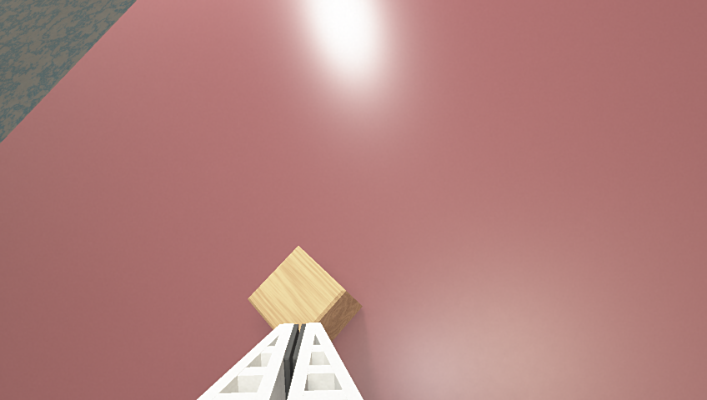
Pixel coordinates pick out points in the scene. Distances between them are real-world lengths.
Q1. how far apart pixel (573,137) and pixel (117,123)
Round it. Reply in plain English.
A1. Roughly 40cm.

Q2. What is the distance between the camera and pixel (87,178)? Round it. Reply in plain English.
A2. Approximately 33cm.

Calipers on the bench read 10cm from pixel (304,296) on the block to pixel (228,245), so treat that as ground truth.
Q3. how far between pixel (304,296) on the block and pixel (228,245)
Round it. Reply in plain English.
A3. It's 10cm, as stated.

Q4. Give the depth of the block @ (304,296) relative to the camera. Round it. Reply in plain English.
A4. It's 19cm away.

